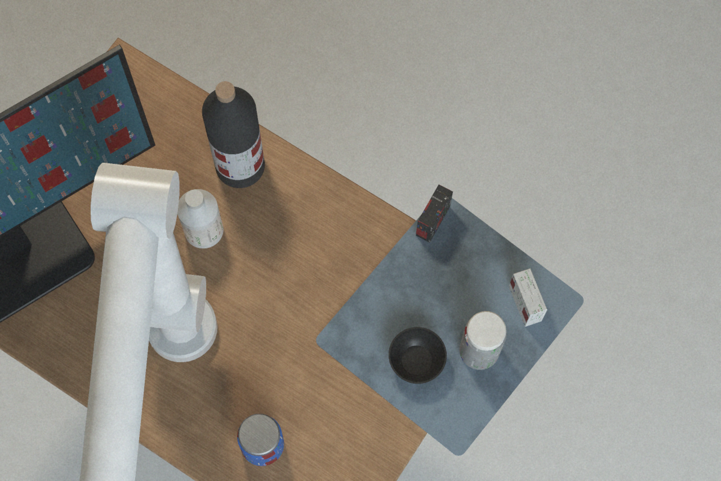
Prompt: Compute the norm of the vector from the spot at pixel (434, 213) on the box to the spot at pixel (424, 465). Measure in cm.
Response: 95 cm.

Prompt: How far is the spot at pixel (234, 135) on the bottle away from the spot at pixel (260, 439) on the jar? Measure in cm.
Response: 49 cm.

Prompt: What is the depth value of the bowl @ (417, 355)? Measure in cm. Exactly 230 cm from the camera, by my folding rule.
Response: 230 cm.

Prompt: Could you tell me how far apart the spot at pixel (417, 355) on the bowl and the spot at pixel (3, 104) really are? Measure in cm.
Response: 153 cm.

